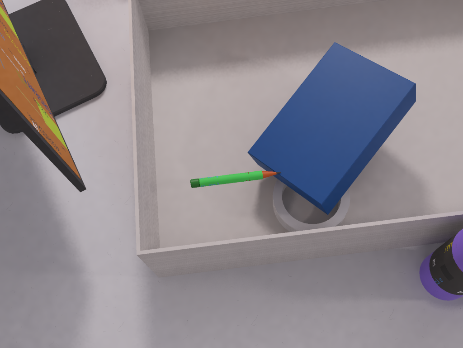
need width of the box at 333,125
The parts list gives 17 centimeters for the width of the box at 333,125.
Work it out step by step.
Real size ≈ 17.0 cm, as given
Answer: 17.0 cm
